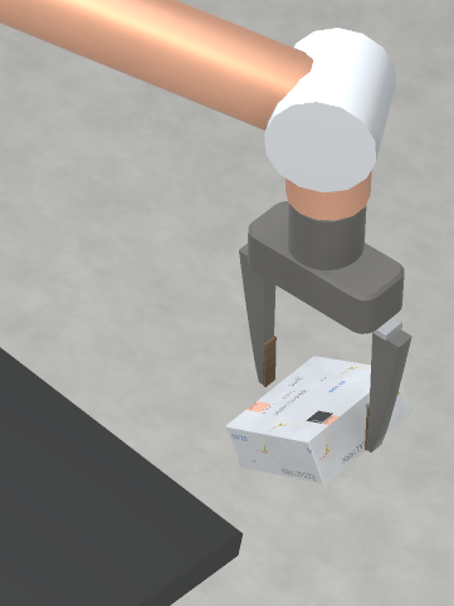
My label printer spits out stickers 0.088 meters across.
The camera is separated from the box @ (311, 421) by 2.19 meters.
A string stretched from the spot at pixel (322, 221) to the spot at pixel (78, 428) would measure 0.53 meters.
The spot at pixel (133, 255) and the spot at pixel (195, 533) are 1.62 meters apart.
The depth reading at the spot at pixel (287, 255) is 2.12 meters.
